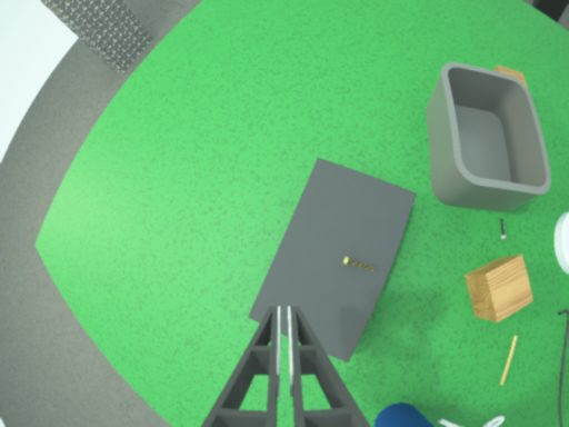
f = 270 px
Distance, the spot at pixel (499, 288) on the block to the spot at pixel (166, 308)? around 387 mm
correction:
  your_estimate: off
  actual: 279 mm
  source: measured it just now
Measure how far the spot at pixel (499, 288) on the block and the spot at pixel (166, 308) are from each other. 279 mm
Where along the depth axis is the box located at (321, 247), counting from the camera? around 182 mm
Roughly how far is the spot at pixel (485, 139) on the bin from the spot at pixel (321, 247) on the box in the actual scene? around 191 mm
